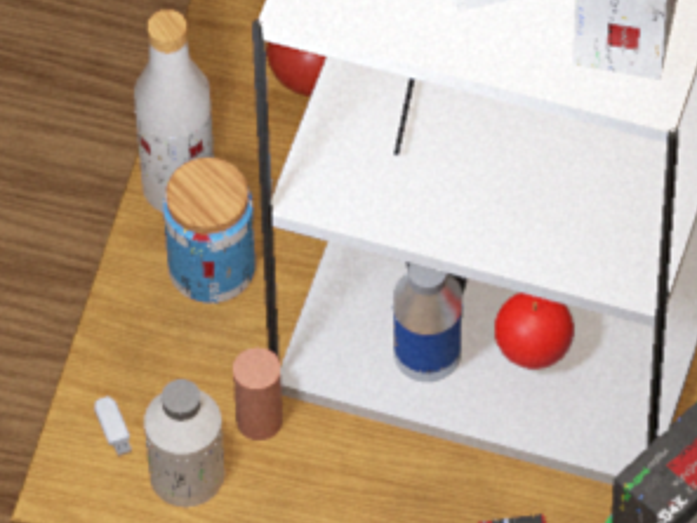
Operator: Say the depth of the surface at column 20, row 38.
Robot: 17.9 feet
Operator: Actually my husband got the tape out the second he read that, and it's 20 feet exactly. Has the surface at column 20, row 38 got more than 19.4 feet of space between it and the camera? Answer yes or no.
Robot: yes
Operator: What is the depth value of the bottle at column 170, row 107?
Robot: 15.8 feet
